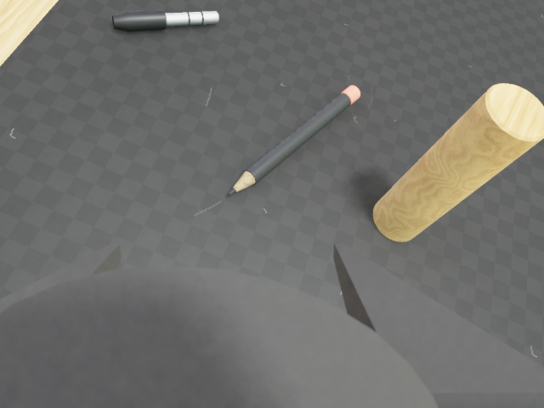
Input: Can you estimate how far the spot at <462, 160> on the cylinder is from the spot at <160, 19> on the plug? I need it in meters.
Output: 0.165 m.
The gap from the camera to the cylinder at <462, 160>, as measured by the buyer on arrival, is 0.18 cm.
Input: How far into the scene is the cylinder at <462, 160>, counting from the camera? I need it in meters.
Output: I think there's been a mix-up: it looks like 0.177 m, not 0.18 cm.
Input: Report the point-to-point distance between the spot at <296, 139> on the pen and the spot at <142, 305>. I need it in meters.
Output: 0.199 m.
